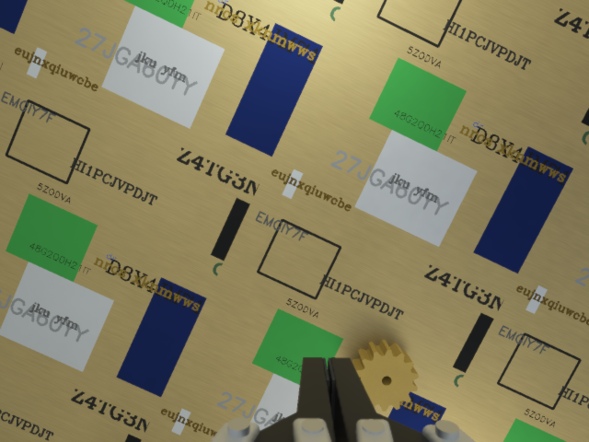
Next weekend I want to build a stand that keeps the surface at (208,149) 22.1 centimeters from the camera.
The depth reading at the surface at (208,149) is 26.8 centimeters.
